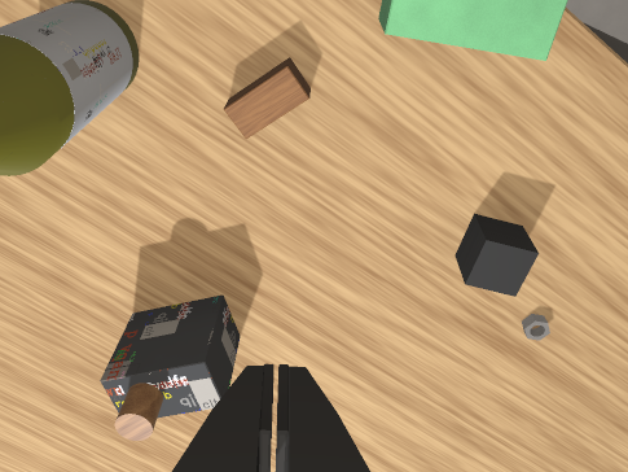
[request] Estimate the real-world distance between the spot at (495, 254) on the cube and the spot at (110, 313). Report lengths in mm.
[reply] They're about 331 mm apart.
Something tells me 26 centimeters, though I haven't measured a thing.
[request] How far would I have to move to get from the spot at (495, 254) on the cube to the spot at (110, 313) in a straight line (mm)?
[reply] roughly 331 mm
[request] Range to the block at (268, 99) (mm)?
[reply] Estimated at 385 mm.
